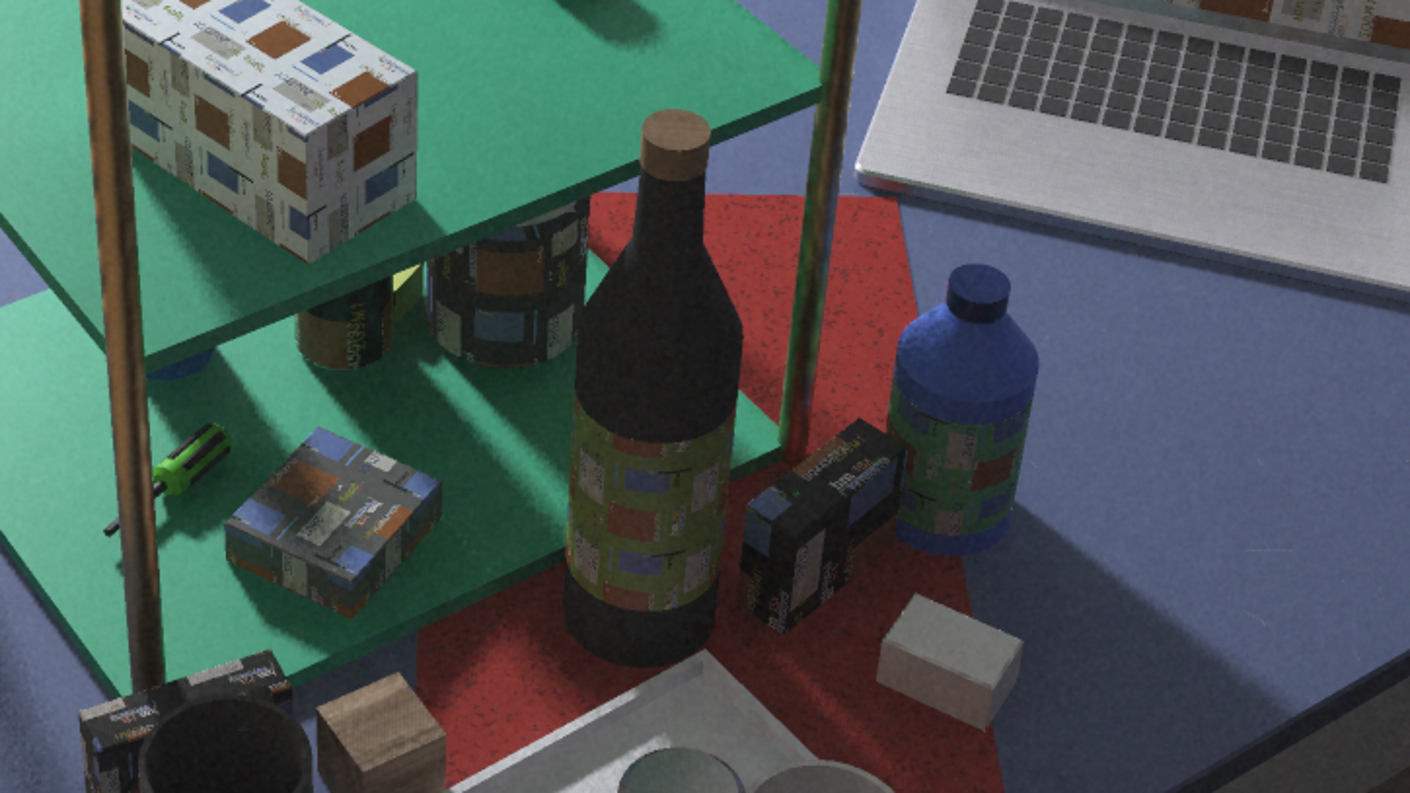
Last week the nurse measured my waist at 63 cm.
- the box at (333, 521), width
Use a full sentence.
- The true width of the box at (333, 521) is 8 cm.
